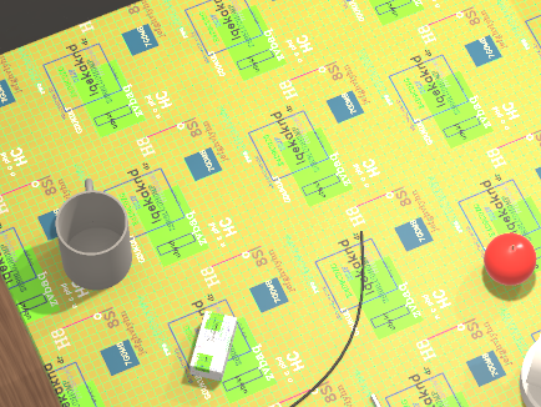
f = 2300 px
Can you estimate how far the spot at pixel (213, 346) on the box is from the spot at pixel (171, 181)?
0.26 m
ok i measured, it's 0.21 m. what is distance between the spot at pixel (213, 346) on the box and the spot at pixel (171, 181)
0.21 m
